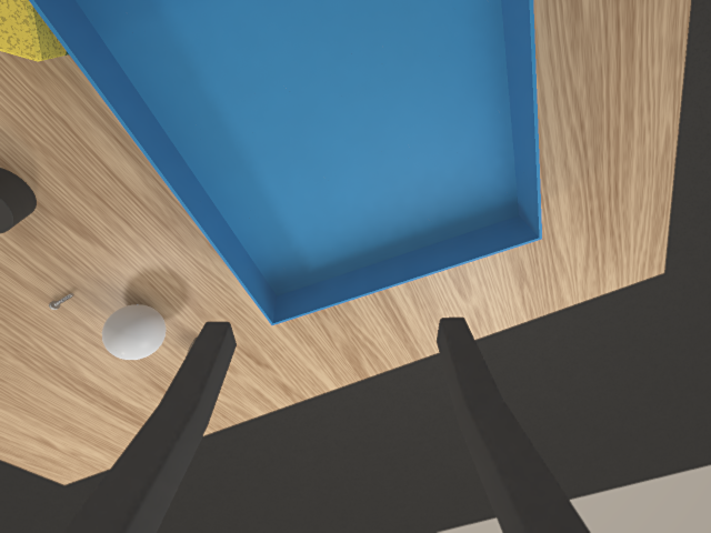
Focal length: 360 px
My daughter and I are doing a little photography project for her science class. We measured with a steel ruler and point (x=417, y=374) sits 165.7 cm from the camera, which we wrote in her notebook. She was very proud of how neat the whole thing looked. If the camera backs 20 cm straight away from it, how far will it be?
185.7 cm.
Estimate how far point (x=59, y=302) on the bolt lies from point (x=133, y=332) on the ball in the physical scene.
About 8 cm.
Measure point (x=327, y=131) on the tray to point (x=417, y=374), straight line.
About 156.8 cm.
